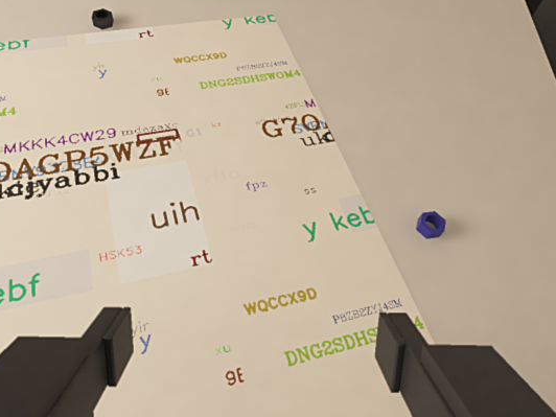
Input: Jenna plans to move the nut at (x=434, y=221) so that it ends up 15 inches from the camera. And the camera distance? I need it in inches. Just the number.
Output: 9.4
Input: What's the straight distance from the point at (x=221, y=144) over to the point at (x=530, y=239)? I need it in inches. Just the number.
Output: 7.1
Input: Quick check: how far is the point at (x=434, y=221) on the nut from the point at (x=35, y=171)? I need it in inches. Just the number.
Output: 8.6
